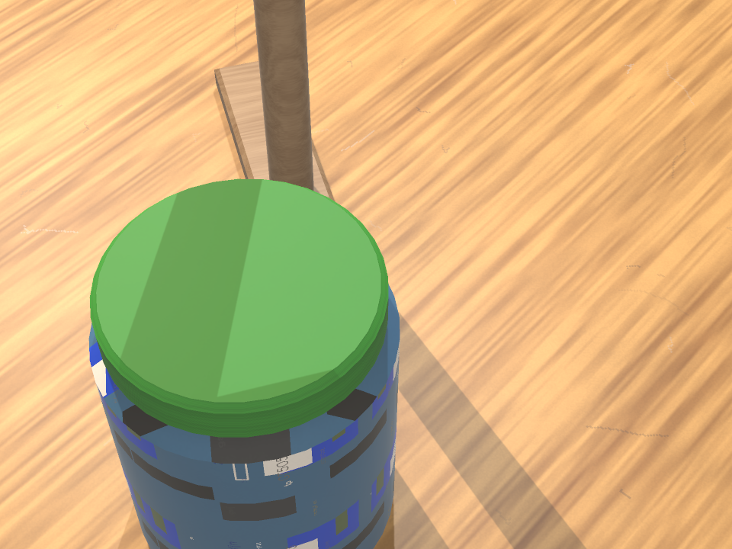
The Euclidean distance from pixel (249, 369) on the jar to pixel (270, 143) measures 16.4 centimetres.
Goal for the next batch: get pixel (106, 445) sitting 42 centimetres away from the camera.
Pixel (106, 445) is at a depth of 41.4 centimetres.
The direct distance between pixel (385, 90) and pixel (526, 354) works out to 14.9 centimetres.
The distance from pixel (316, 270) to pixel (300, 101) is 12.6 centimetres.
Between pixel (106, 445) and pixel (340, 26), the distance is 23.5 centimetres.
